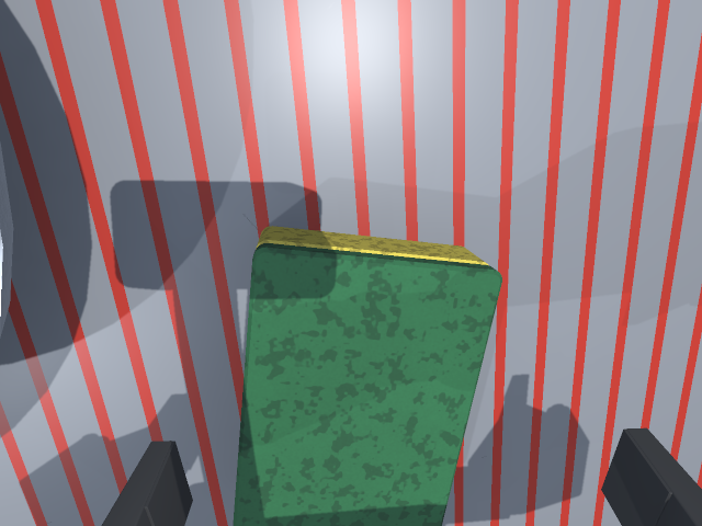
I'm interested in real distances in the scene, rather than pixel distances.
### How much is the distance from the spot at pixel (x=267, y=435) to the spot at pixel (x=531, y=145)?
About 11.1cm.

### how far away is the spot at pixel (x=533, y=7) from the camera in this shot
About 11.6cm.

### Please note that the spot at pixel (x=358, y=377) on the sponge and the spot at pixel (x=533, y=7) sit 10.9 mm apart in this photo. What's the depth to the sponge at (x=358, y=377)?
About 11.3cm.

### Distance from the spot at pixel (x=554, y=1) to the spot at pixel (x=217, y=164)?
About 10.1cm.

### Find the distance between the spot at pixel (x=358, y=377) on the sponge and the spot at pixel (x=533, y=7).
10.9 mm can't be right. It looks like about 10.9cm.

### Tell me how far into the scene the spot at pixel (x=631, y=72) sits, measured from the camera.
About 12.4cm.

